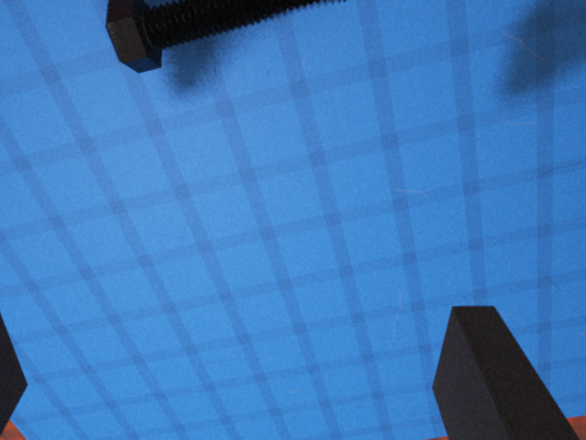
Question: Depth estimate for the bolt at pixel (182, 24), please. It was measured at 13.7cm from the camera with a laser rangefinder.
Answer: 13.7cm.

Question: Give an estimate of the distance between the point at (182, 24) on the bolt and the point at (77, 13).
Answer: 3.7cm.

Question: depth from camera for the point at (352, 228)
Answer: 18.9cm.

